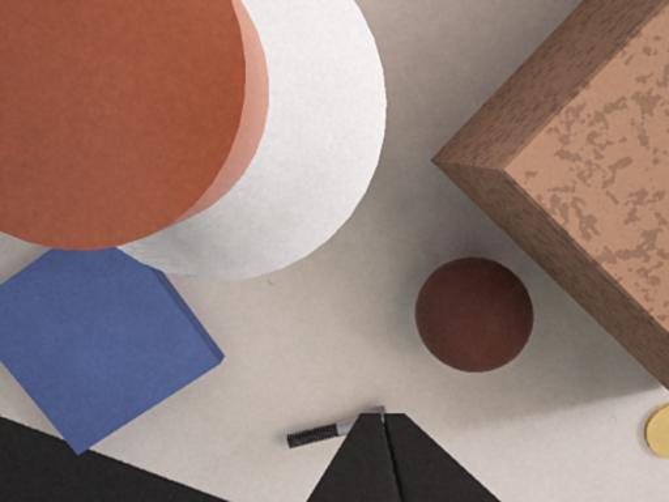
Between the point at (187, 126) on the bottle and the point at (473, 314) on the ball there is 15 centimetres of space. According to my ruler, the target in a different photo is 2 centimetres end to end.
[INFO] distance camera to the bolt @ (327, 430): 23 centimetres
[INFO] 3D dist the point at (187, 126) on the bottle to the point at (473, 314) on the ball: 15 centimetres
